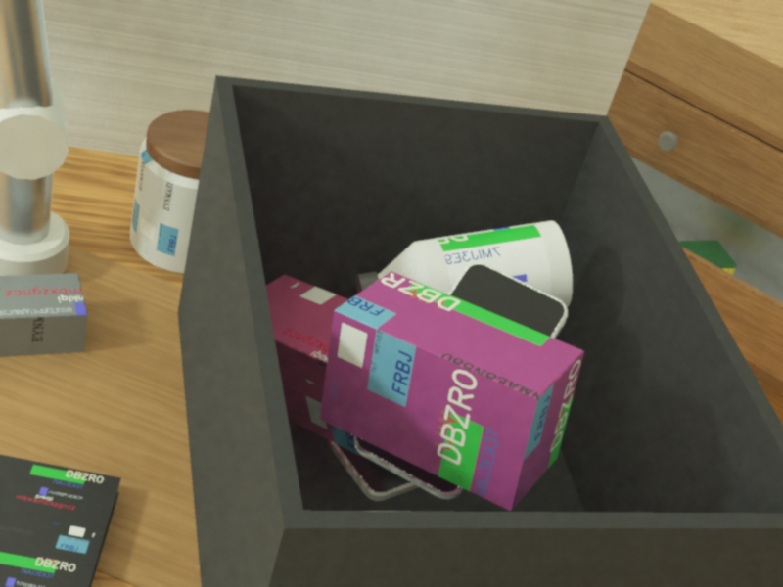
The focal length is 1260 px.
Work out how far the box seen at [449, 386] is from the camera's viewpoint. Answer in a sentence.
The depth of the box seen at [449, 386] is 0.696 m.
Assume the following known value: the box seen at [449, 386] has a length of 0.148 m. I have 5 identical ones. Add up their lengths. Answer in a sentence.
It works out to 0.74 m.
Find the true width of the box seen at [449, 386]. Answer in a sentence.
For the box seen at [449, 386], the width is 0.099 m.
